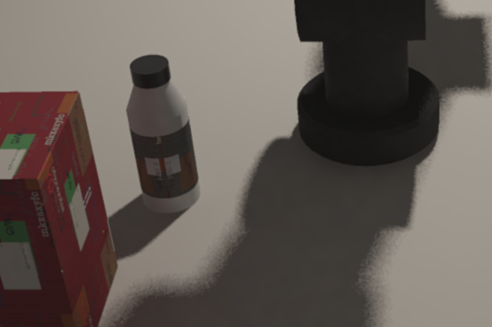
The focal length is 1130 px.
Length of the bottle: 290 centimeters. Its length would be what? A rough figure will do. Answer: I think there's been a mix-up: it looks like 13 centimeters, not 290 centimeters.
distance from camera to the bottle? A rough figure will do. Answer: 88 centimeters
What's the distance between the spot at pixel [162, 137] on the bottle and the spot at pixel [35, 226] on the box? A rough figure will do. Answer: 18 centimeters
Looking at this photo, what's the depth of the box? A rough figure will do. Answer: 71 centimeters
